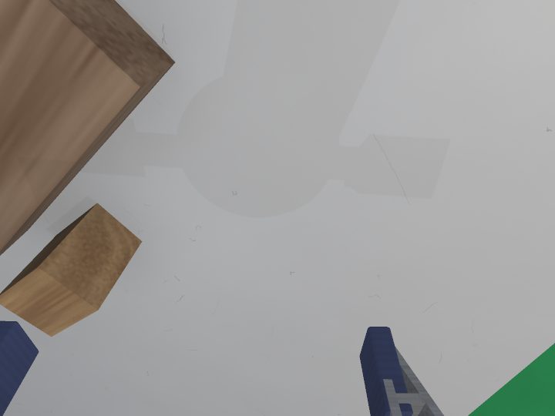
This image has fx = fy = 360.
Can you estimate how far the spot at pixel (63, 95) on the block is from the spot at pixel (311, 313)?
around 193mm
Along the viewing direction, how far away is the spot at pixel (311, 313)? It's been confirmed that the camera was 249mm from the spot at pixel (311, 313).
249mm
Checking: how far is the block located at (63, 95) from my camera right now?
around 134mm
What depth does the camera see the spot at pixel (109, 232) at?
around 210mm
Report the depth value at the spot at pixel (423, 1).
around 138mm
